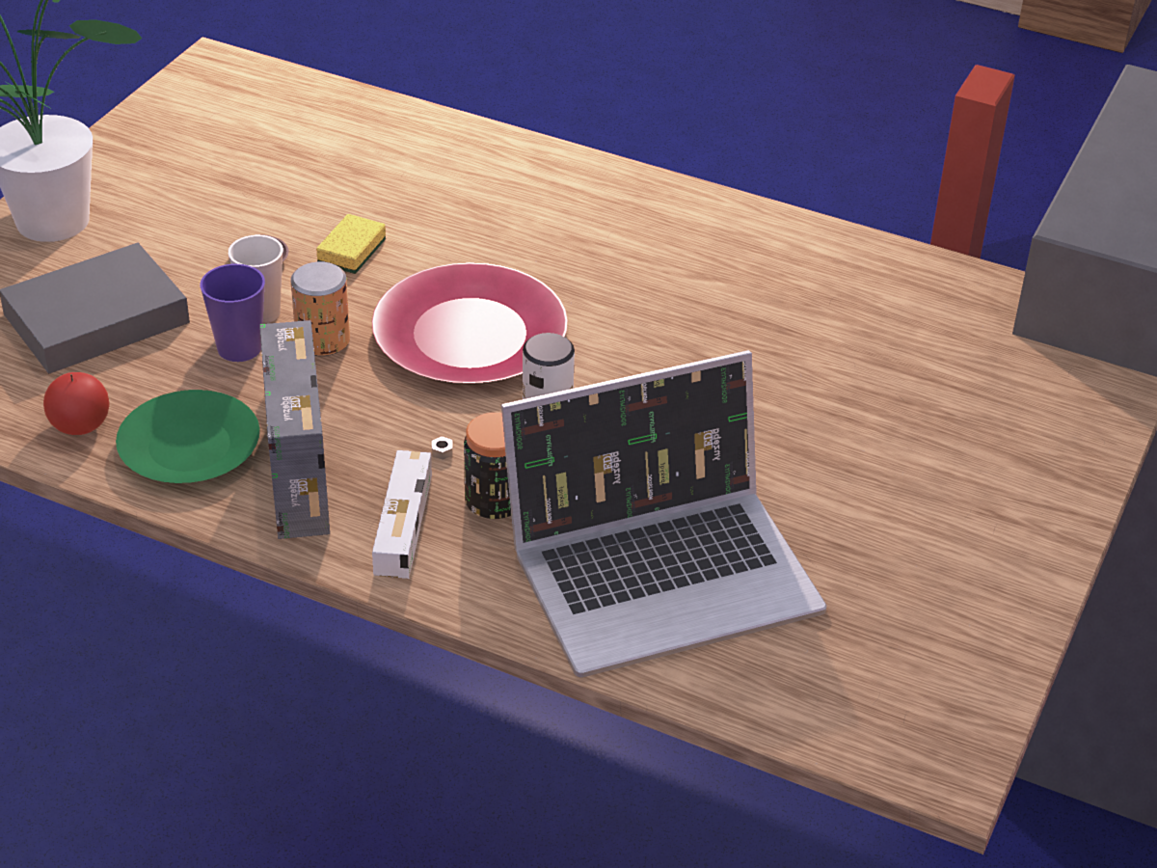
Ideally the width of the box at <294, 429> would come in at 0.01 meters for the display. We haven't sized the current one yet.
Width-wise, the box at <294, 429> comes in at 0.06 meters.
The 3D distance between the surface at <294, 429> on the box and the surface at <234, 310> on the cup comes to 0.34 meters.
